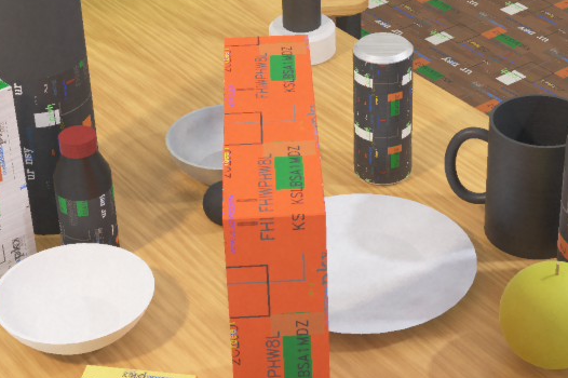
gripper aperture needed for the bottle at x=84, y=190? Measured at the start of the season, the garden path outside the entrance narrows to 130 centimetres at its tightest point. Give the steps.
Distance ≈ 115.1 cm
Edges: (55, 191), (111, 184)
Apparent size = √((111 - 55)² + (191 - 184)²) = 56 px
Focal length ≈ 1410 px
Physical size = distance × apparent size / focal length = 115.1 × 56 / 1410 = 4.6 cm
